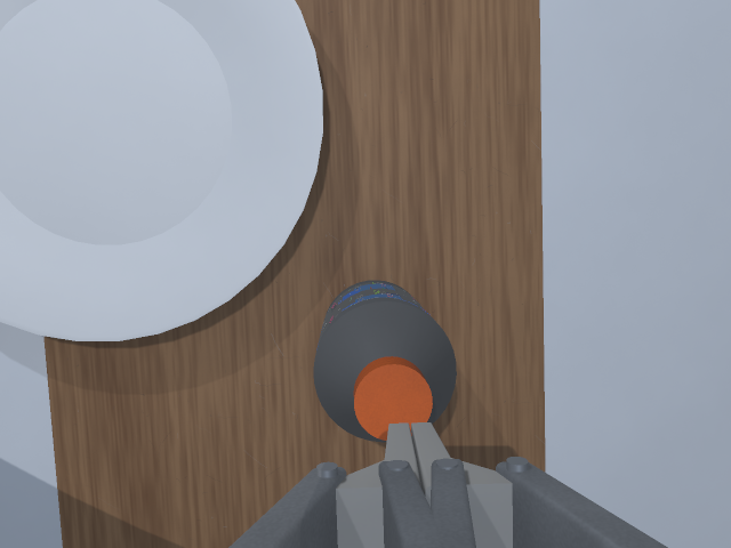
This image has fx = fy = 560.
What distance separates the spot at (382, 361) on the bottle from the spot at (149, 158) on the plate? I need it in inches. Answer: 8.4 inches.
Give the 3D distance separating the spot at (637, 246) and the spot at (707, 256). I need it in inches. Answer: 1.8 inches.
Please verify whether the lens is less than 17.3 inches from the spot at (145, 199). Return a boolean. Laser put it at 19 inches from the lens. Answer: False
